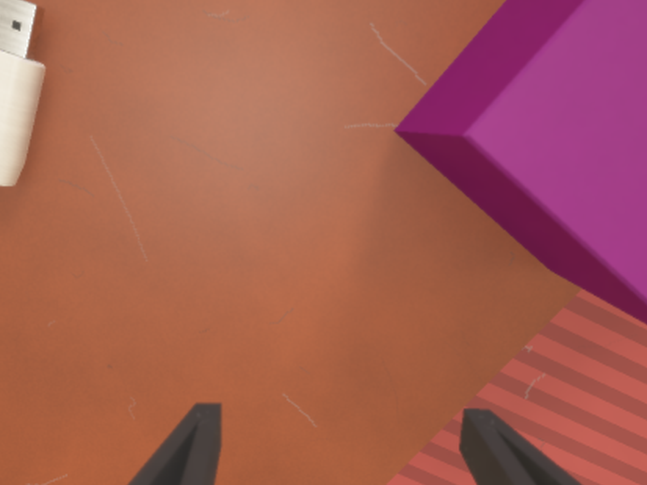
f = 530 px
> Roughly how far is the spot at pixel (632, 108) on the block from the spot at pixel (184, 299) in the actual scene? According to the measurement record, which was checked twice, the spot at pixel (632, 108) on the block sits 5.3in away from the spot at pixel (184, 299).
5.3in
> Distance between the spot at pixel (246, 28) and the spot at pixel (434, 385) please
5.3in
